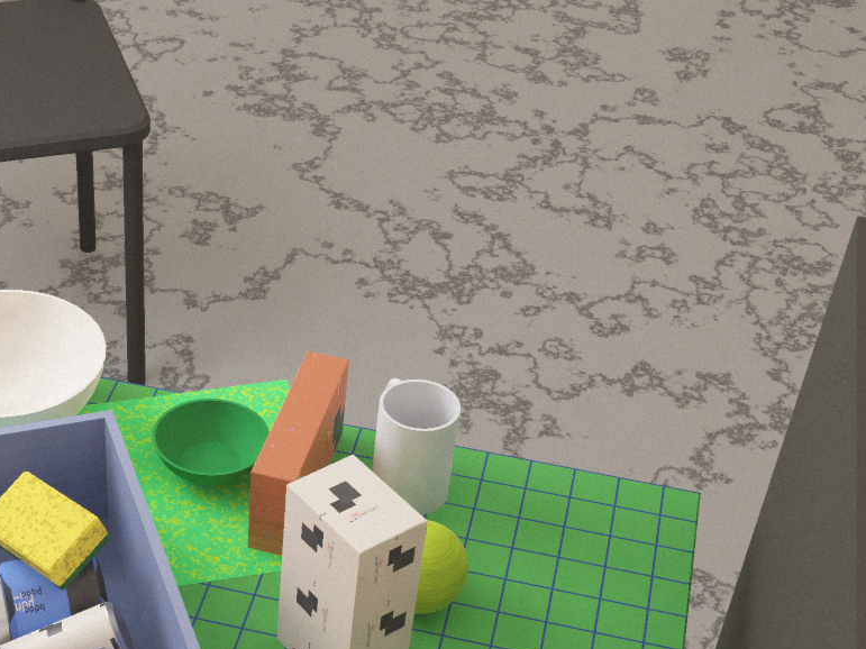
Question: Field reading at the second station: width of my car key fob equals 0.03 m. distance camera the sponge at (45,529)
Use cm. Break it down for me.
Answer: Physical span: about 6.2 cm
Edges: (23, 560), (67, 497)
Apparent span = sqrt((67 - 23)^2 + (560 - 497)^2) = 77 px
Focal length: about 1670 px
Depth = focal length * physical span / apparent span = 1670 * 6.2 / 77 = 134.5 cm
